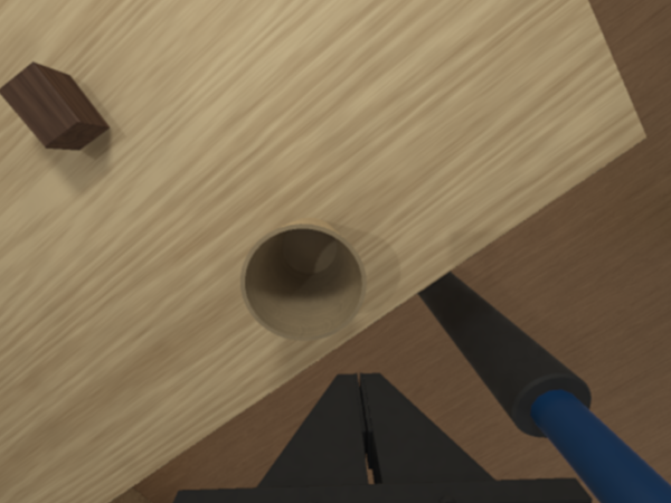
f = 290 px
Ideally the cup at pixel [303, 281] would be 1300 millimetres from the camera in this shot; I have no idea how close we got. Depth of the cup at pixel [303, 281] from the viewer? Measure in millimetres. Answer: 275 millimetres
